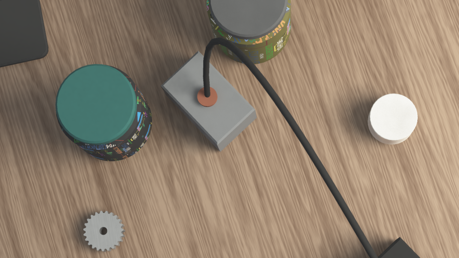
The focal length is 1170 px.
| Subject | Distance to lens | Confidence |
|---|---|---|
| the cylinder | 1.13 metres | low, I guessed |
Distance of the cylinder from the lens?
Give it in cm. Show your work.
Real size ~ 4.8 cm
Opposite edges: (370, 109), (414, 128)
Apparent size = sqrt((414 - 370)**2 + (128 - 109)**2) = 48 px
Distance from the camera = focal length * real size / apparent size = 1170 * 4.8 / 48 = 117.0 cm
